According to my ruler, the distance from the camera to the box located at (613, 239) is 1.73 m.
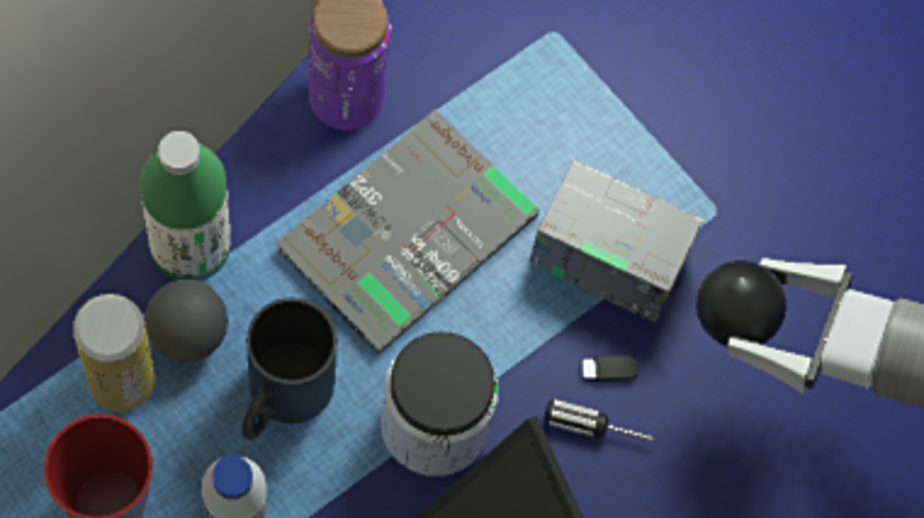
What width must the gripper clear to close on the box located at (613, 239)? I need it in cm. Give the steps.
Depth = 173.0 cm (given)
Opposite edges: (548, 209), (677, 270)
Span in pixels = sqrt((677 - 548)**2 + (270 - 209)**2) = 143 px
Focal length ~ 2090 px
Real span = depth * span in pixels / focal length = 173.0 * 143 / 2090 = 11.8 cm
